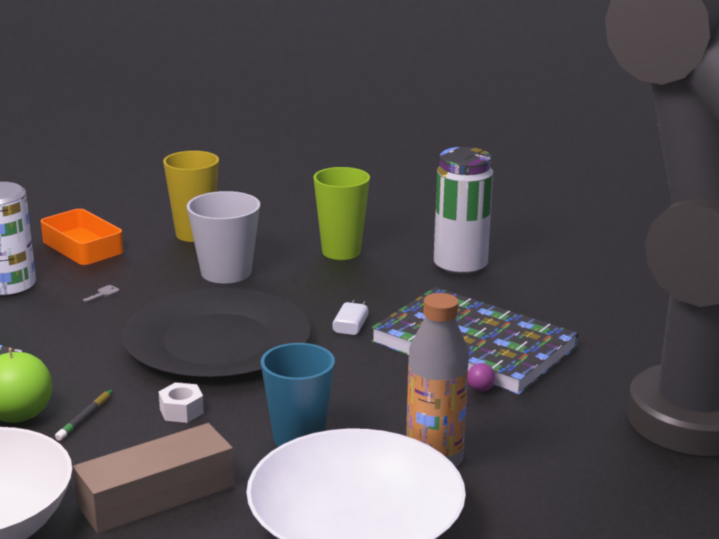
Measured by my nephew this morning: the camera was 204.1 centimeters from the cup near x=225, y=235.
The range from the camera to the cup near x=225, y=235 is 204.1 centimeters.
